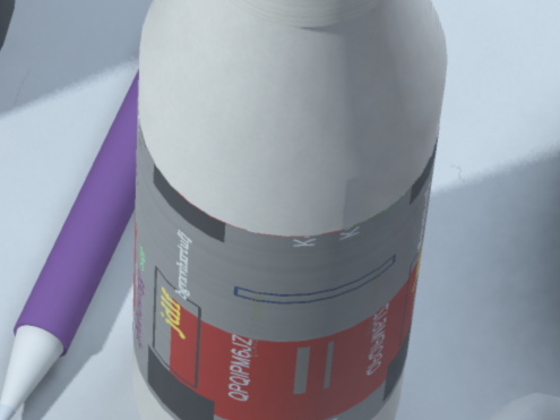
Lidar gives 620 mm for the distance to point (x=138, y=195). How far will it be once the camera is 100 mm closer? 520 mm
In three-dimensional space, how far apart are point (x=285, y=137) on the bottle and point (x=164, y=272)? 52 mm
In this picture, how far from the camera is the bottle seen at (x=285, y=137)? 576 mm
